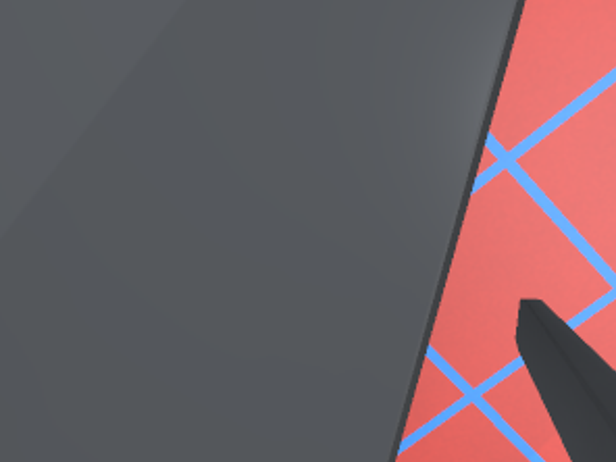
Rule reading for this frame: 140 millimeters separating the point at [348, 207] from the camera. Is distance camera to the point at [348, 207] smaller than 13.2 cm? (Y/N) N
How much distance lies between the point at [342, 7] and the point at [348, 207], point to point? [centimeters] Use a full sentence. Measured point to point, the point at [342, 7] and the point at [348, 207] are 2.9 cm apart.
